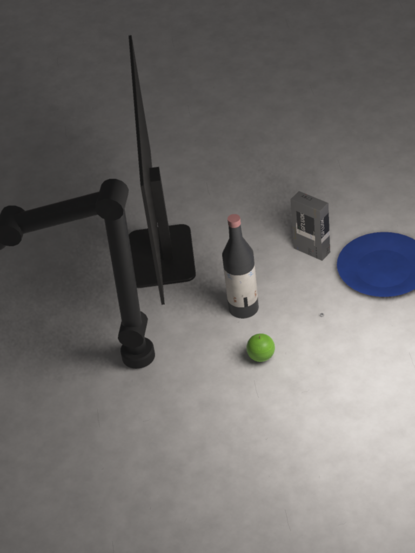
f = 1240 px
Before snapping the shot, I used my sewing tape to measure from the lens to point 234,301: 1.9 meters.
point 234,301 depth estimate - 1.9 meters
